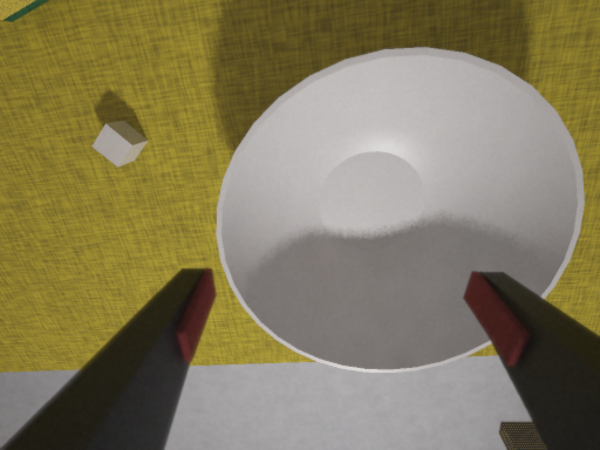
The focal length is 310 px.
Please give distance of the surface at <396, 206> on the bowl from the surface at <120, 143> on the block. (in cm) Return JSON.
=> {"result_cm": 20.4}
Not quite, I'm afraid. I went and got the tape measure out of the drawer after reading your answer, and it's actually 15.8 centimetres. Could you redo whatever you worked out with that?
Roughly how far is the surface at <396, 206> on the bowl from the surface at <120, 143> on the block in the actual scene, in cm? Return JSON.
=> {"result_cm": 15.8}
